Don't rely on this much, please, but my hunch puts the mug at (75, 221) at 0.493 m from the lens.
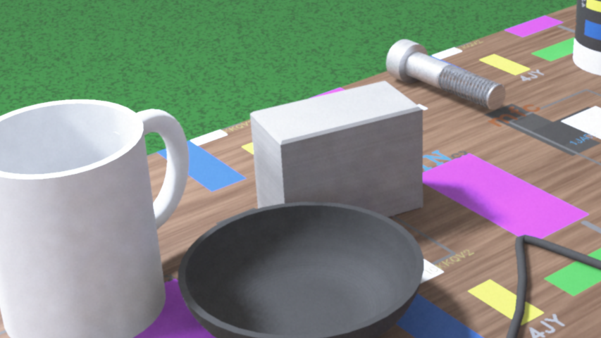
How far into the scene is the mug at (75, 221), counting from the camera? 0.422 m
